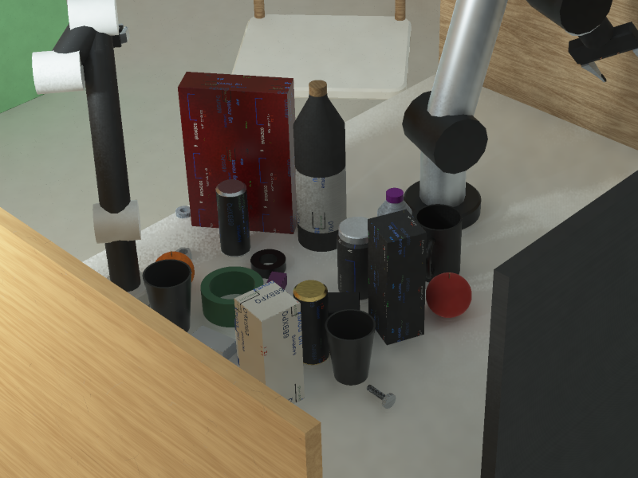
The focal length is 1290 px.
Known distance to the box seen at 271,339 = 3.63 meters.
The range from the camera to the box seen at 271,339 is 3.63 meters.
